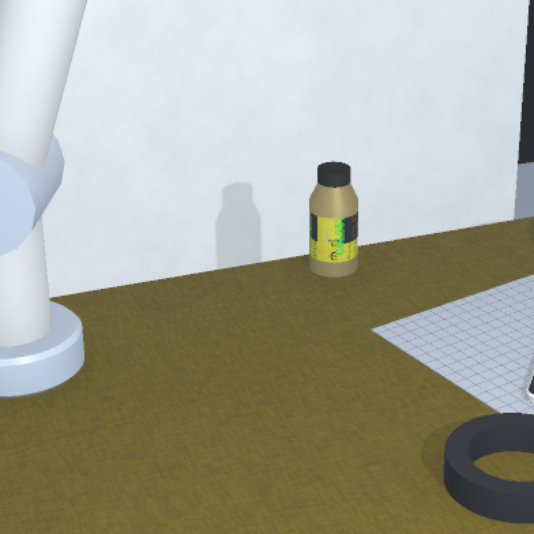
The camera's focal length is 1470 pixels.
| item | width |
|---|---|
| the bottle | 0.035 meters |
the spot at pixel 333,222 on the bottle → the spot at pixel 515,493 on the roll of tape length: 0.329 meters
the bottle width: 0.035 meters
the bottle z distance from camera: 1.072 meters
